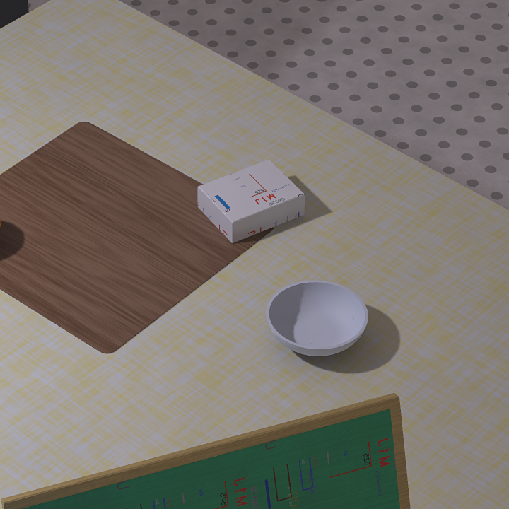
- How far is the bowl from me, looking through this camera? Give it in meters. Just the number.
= 1.92
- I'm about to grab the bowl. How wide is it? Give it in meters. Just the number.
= 0.1
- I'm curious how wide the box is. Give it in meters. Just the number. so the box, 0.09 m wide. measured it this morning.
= 0.09
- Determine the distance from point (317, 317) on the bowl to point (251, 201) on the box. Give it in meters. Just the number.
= 0.15
